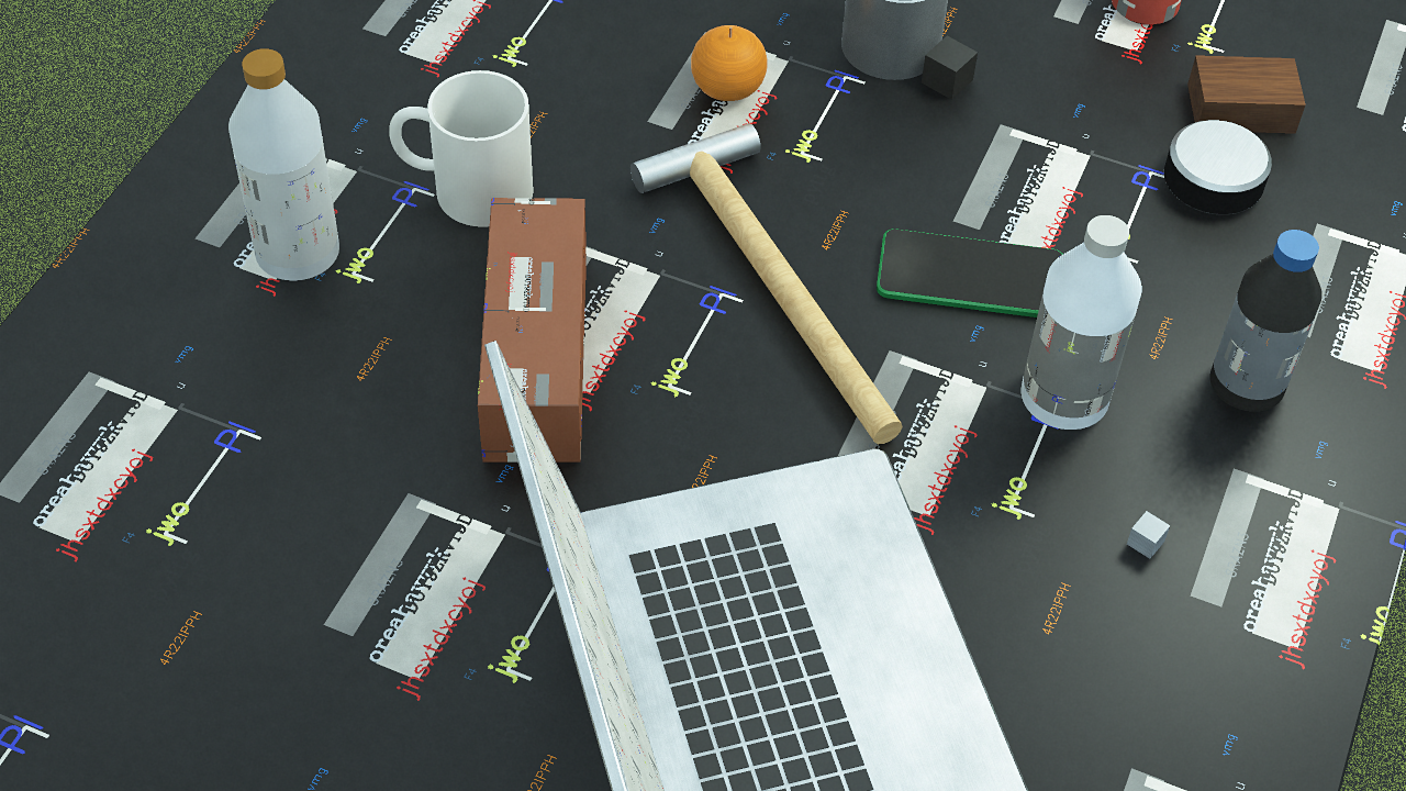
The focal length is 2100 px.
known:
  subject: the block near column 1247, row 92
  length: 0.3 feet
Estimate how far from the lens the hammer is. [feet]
approx. 5.3 feet
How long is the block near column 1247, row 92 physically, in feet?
0.3 feet
